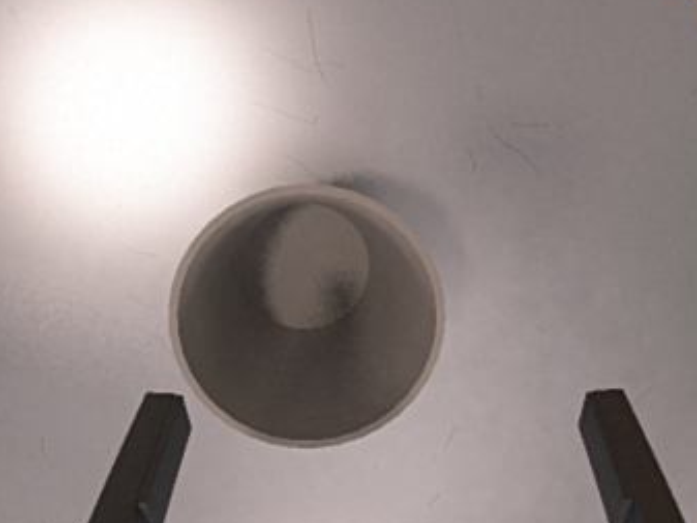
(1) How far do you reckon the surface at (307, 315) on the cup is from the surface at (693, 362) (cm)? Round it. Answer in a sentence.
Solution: As the crow flies, the surface at (307, 315) on the cup to the surface at (693, 362) is 22 cm.
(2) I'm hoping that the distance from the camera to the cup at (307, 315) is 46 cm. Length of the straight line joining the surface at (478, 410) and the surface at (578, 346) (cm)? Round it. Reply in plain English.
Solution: Straight-line distance, the surface at (478, 410) to the surface at (578, 346): 6 cm.
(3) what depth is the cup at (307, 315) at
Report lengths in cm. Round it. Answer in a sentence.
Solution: The distance from the camera to the cup at (307, 315) is 28 cm.
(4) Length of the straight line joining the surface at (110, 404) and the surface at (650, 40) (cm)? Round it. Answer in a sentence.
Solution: Between the surface at (110, 404) and the surface at (650, 40), the distance is 32 cm.
